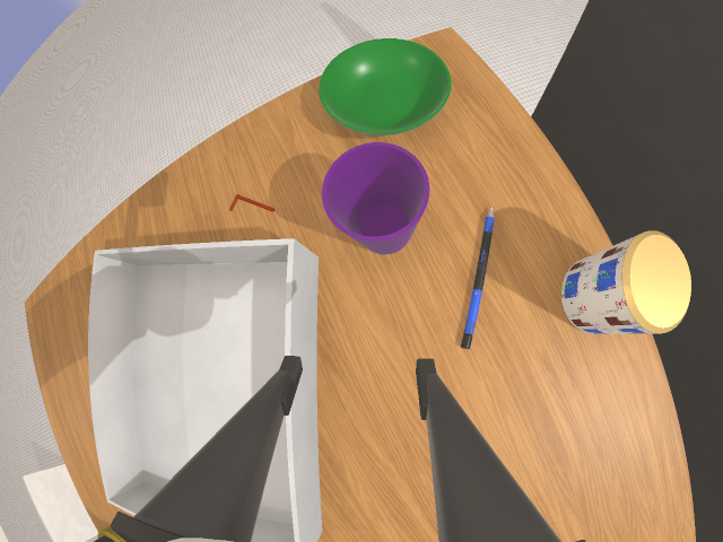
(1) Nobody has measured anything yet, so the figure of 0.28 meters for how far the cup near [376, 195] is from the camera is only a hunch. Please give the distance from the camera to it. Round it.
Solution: Roughly 0.29 meters from the viewpoint.
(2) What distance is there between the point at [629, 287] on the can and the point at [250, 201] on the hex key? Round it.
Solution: The distance is about 0.34 meters.
